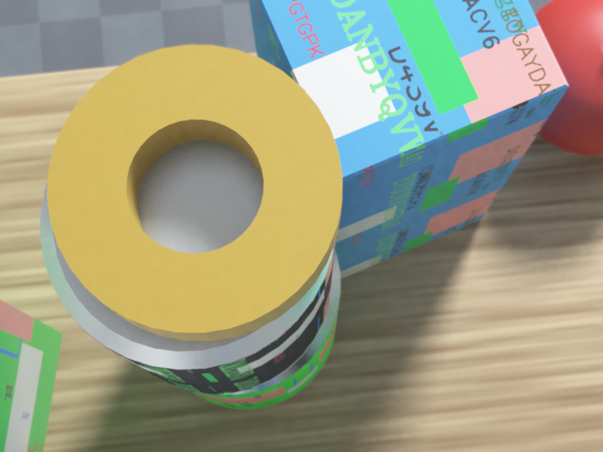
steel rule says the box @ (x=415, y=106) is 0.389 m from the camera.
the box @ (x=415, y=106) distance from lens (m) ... 0.389
